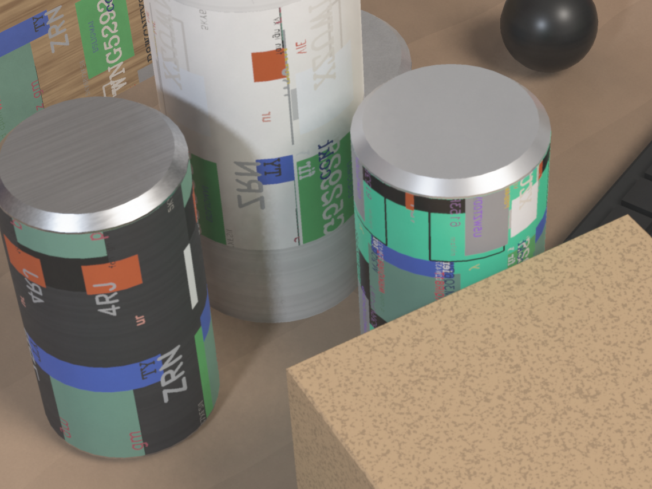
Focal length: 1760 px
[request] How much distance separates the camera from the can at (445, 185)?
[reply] 558 millimetres.
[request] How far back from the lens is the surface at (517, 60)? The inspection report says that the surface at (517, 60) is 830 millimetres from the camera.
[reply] 830 millimetres.
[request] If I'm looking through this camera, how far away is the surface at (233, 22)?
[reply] 623 millimetres.
